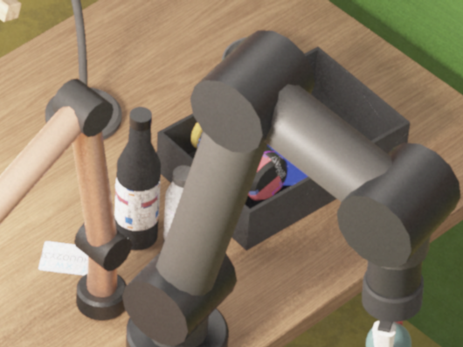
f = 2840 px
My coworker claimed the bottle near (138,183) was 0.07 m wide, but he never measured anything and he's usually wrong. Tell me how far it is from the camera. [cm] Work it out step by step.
True size ~ 6.0 cm
Edges: (116, 177), (160, 179)
Size in pixels = sqrt((160 - 116)**2 + (179 - 177)**2) = 44 px
Distance = focal length * true size / size in pixels = 2840 * 6.0 / 44 = 387.3 cm
